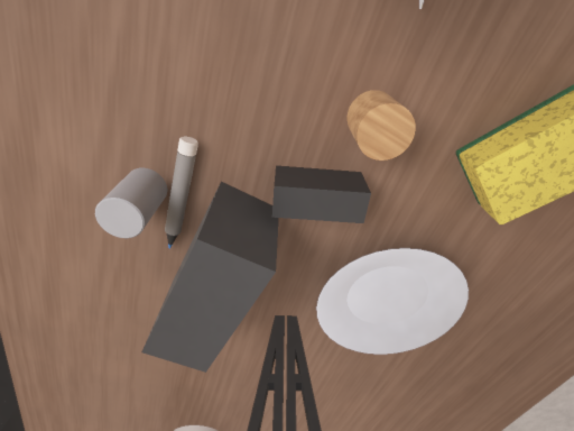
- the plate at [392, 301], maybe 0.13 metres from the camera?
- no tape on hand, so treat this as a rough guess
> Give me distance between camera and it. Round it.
about 0.34 metres
